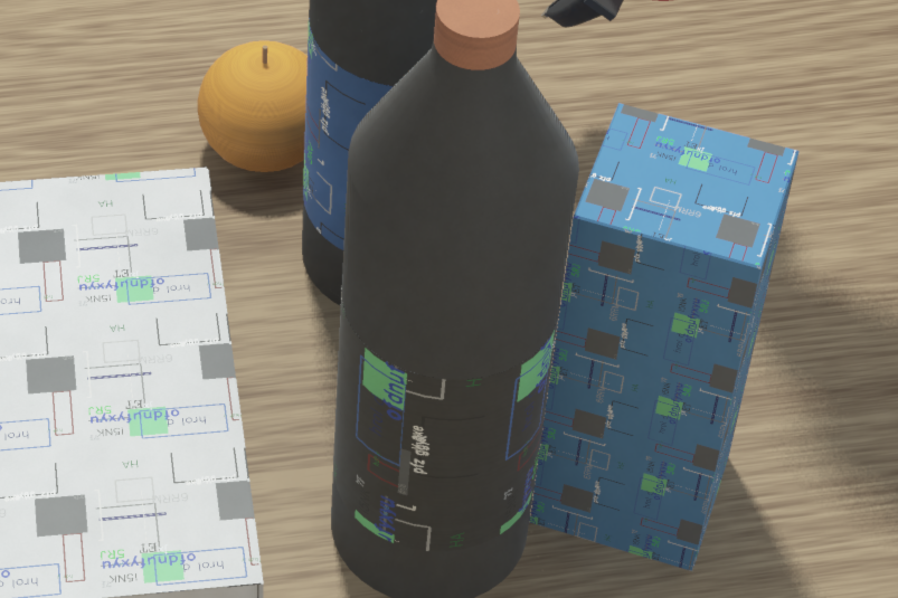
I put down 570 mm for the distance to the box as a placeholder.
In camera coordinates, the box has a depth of 1039 mm.
